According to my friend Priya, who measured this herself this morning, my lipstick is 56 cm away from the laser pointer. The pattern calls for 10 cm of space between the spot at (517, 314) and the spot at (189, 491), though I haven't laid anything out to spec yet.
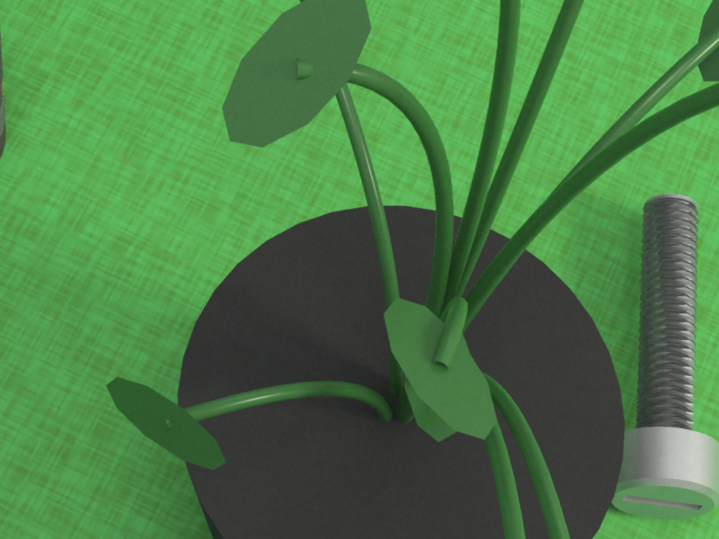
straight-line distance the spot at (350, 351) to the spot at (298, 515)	5 cm
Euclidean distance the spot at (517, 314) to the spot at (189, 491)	15 cm
